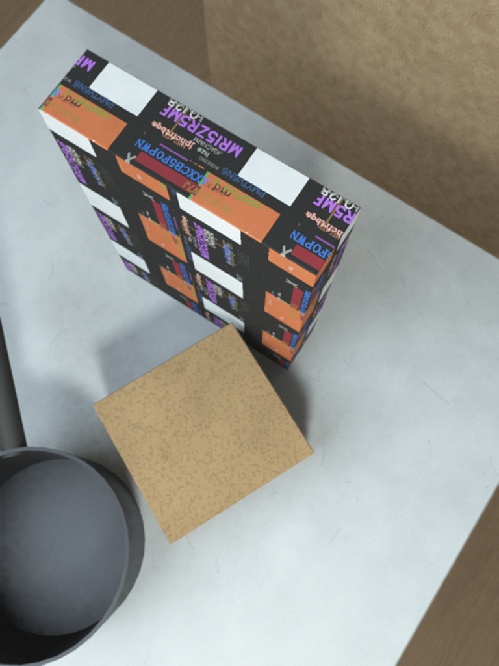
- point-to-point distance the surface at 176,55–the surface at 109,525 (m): 1.37
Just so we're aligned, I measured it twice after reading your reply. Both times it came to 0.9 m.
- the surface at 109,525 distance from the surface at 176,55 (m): 0.9
